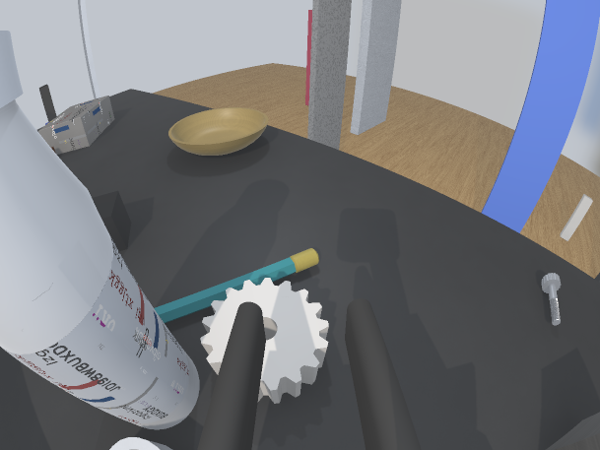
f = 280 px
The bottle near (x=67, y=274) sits 38 millimetres from the camera.
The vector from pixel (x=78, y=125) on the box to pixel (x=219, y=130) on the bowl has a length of 198 millimetres.
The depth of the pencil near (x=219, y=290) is 130 millimetres.
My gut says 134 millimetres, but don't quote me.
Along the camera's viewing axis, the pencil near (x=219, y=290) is 130 millimetres out.
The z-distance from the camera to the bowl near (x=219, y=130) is 288 millimetres.
